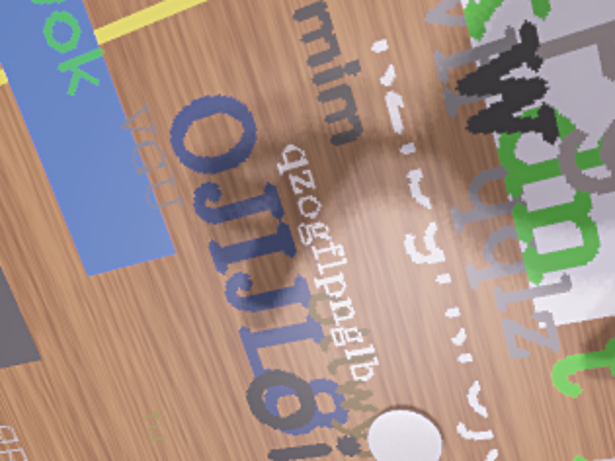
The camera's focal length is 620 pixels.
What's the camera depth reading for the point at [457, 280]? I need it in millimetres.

approx. 164 millimeters

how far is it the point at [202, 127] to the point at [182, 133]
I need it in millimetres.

approx. 6 millimeters

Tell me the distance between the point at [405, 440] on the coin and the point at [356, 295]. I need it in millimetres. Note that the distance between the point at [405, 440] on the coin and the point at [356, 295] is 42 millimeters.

42 millimeters

